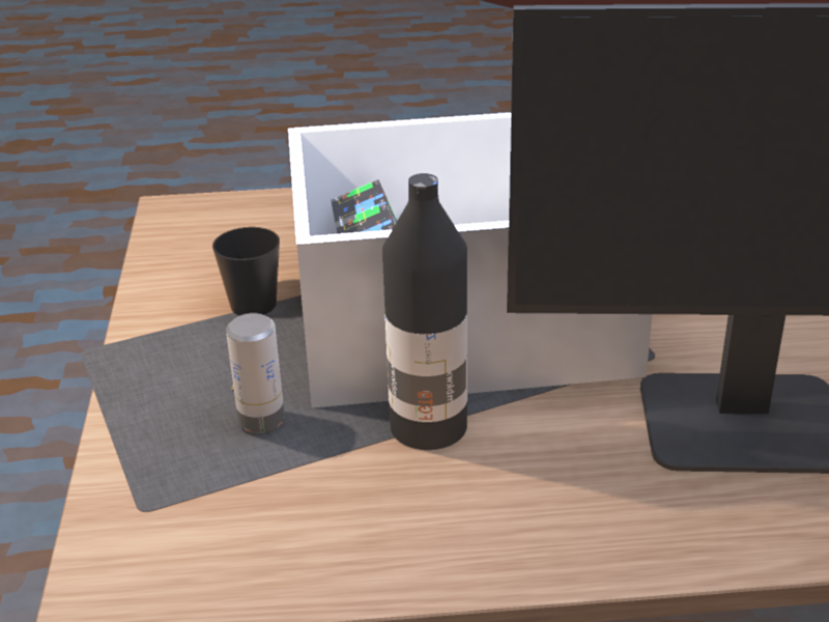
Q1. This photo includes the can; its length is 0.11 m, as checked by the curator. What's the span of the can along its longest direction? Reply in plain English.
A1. The span of the can along its longest direction is 0.11 m.

